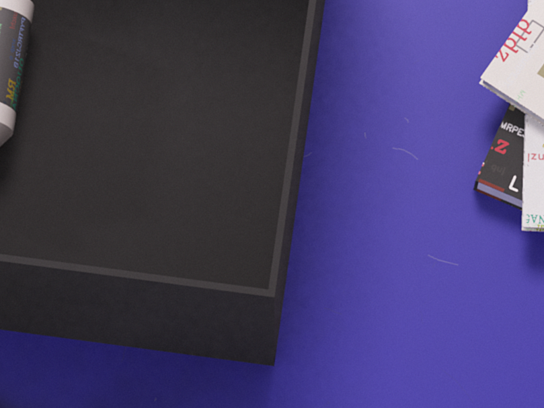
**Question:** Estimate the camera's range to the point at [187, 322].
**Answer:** Approximately 2.13 meters.

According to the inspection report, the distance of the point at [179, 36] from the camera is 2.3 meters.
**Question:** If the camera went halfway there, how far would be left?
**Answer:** That comes to 1.15 meters.

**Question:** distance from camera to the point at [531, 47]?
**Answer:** The depth is 2.25 meters.

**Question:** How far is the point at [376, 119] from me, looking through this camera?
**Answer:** The depth is 2.28 meters.

